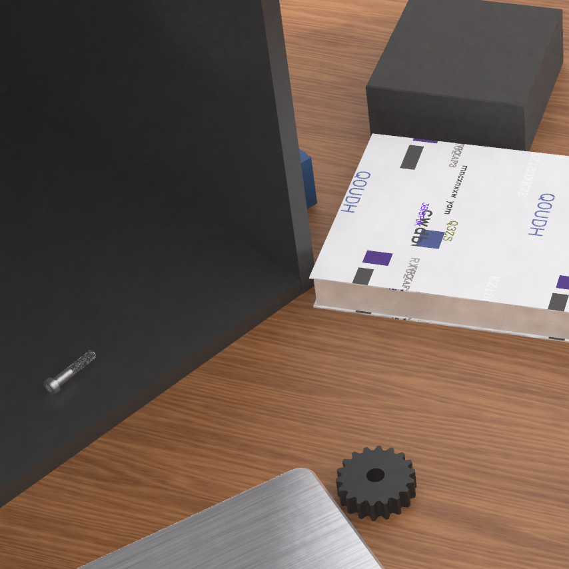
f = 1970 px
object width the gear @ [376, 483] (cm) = 4.1
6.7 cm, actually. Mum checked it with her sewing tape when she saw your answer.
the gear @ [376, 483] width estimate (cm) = 6.7
